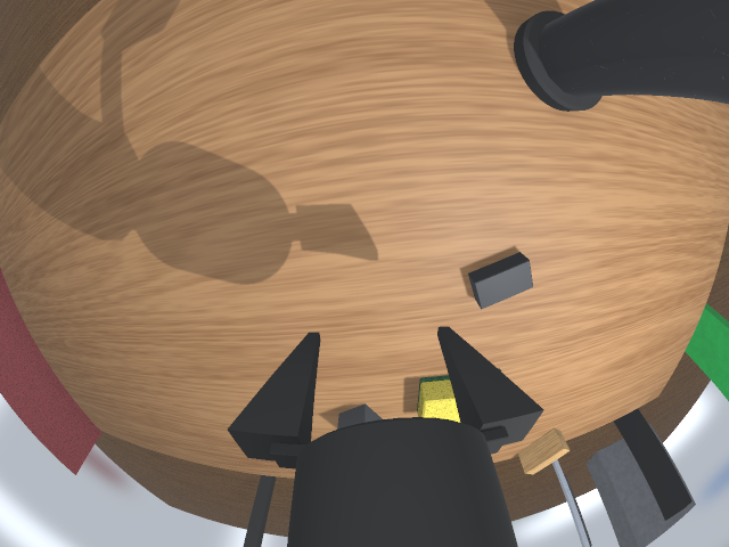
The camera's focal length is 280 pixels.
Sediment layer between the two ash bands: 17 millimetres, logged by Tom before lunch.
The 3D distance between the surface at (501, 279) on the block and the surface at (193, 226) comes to 278 millimetres.
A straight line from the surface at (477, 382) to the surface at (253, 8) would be 302 millimetres long.
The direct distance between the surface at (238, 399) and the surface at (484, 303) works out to 323 millimetres.
